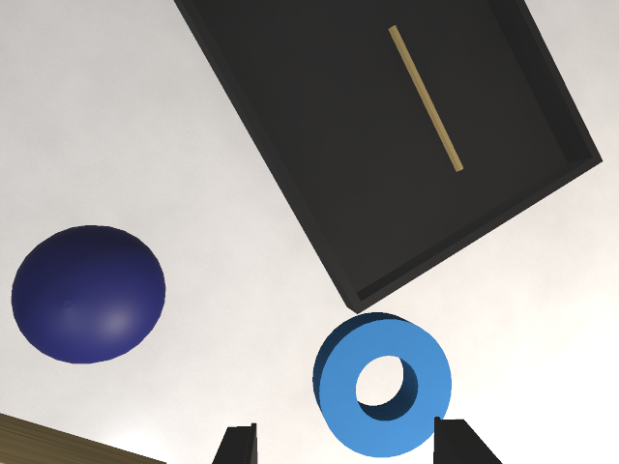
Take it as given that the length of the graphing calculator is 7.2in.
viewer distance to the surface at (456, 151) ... 9.2in.
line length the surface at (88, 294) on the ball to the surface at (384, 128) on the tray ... 6.3in.
